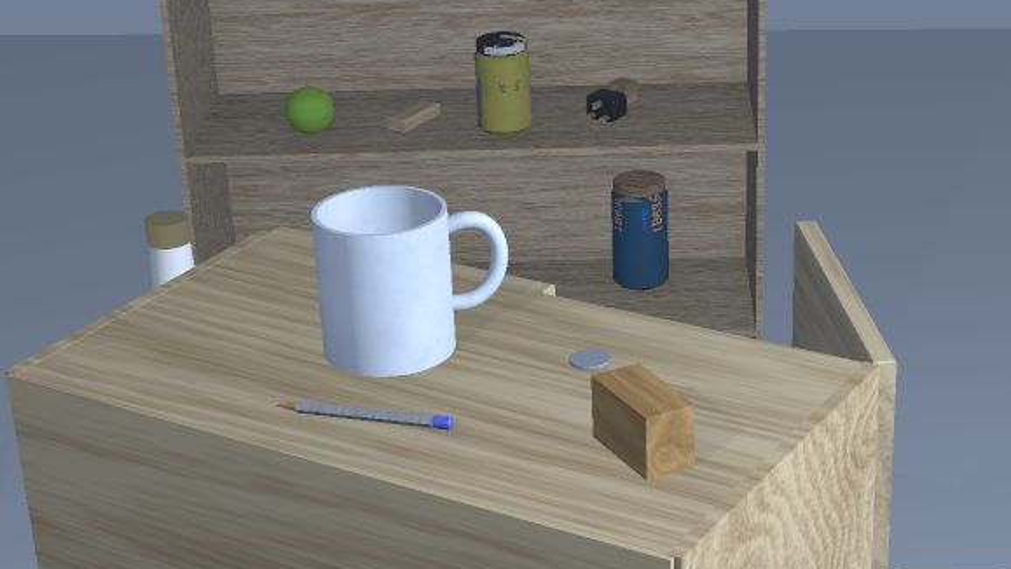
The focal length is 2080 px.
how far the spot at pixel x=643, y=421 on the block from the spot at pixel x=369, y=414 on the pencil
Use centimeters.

~16.5 cm

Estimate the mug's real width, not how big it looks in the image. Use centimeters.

~11.3 cm

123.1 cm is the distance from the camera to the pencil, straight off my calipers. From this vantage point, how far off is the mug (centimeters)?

~126 cm

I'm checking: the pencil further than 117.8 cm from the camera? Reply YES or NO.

YES

